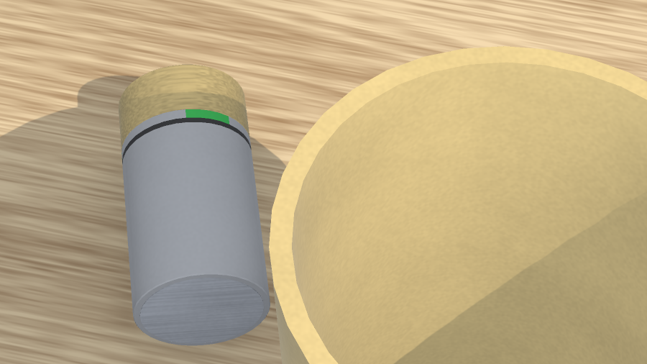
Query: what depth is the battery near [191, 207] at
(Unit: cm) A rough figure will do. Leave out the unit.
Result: 33
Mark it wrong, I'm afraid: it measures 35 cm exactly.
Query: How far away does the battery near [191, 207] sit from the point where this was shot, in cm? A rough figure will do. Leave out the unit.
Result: 35
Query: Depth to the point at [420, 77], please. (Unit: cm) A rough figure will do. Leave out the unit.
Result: 27
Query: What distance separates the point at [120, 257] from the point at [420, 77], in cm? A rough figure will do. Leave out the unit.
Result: 13
